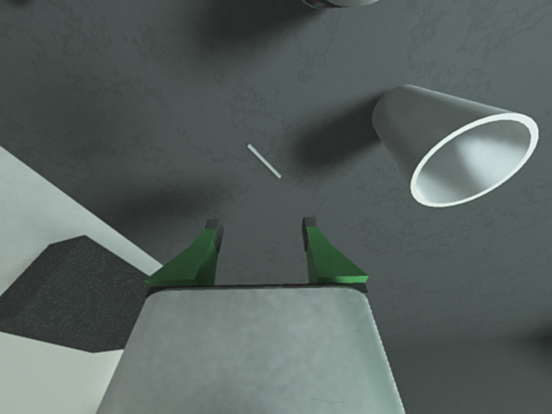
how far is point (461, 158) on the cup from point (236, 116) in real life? 19.2 centimeters
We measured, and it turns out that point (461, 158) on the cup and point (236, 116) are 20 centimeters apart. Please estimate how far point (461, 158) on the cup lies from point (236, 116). 20 centimeters
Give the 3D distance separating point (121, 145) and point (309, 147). 20.8 centimeters
